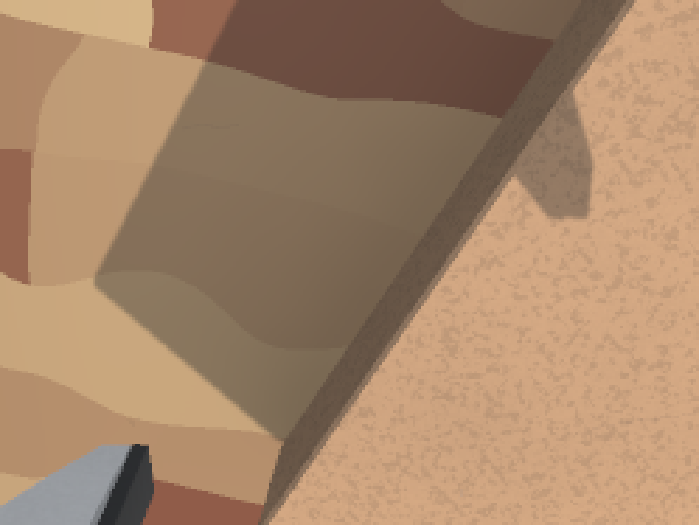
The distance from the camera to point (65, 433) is 8.2 in.
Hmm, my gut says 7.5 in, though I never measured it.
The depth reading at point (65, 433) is 8.2 in.
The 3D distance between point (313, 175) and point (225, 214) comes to 0.7 in.
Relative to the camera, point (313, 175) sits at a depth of 6.8 in.
